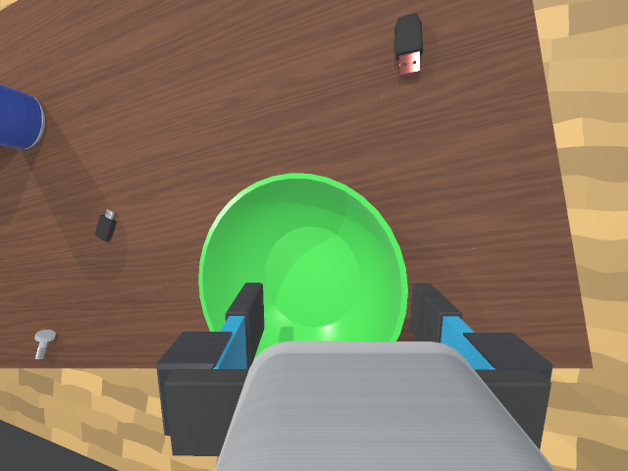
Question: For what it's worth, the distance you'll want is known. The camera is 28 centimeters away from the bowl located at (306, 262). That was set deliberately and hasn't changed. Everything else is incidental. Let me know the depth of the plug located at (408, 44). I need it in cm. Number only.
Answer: 24.4

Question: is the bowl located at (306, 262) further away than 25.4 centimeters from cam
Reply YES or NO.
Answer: YES.

